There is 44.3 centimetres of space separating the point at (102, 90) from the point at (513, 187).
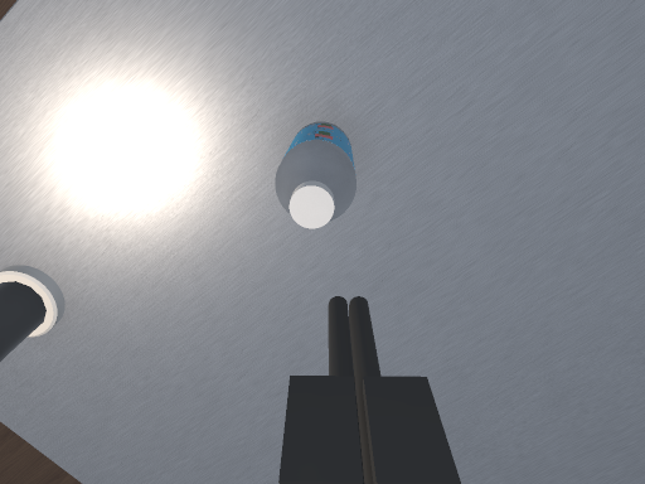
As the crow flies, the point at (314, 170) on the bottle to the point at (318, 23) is 19.7 centimetres.
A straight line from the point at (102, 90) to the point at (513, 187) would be 44.3 centimetres long.
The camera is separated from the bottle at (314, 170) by 32.8 centimetres.
